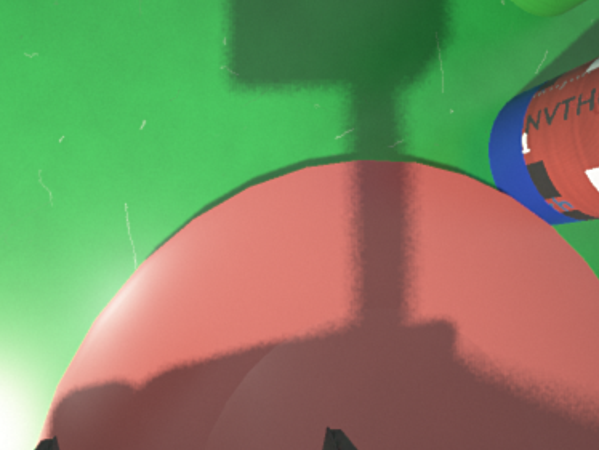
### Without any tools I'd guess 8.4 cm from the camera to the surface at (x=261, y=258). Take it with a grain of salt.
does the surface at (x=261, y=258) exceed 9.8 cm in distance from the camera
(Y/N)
Y

